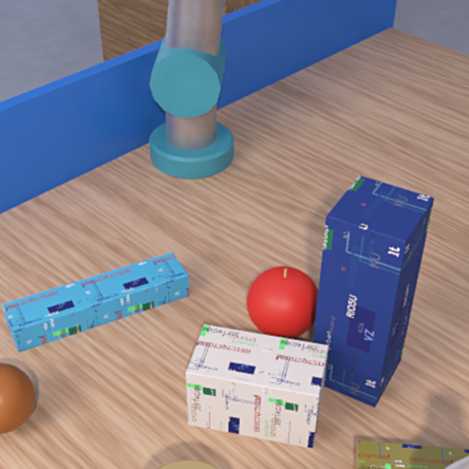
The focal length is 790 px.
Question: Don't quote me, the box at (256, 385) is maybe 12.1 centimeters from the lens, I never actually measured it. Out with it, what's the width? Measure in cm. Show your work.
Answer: Distance from the camera ≈ 71.6 cm
Endpoints: (186, 374), (321, 397)
Size in the image = √((321 − 186)² + (397 − 374)²) = 137 px
Real size = distance from the camera × size in the image ÷ focal length = 71.6 × 137 ÷ 790 = 12.4 cm
